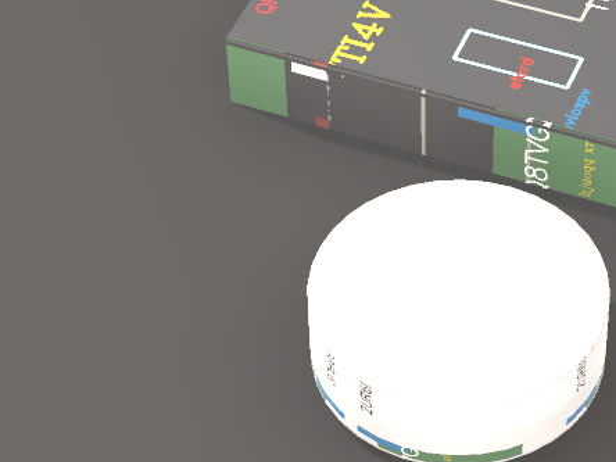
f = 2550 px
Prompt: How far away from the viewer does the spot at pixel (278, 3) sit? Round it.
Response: Maybe 80 centimeters.

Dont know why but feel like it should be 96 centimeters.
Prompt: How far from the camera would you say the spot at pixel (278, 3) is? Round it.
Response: Around 80 centimeters.

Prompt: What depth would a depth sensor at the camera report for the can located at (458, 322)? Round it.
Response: 70 centimeters from the camera.

